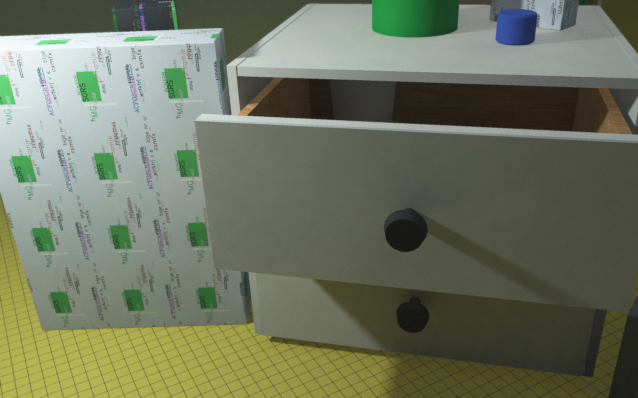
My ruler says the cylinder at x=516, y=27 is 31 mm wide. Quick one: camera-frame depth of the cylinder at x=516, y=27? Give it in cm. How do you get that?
Actual span: about 3.1 cm (your figure)
Edges: (497, 25), (535, 28)
Span in the image = sqrt((535 - 497)^2 + (28 - 25)^2) = 38 px
Focal length: about 630 px
Distance = focal length * actual span / span in the image = 630 * 3.1 / 38 = 51.4 cm
